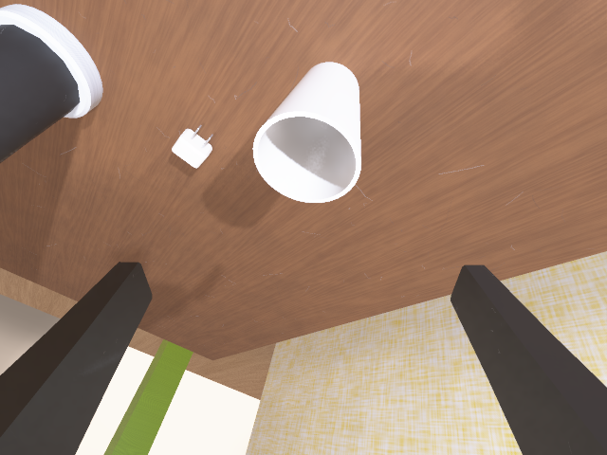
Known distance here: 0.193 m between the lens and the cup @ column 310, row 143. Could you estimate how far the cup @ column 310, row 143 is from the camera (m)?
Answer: 0.193 meters
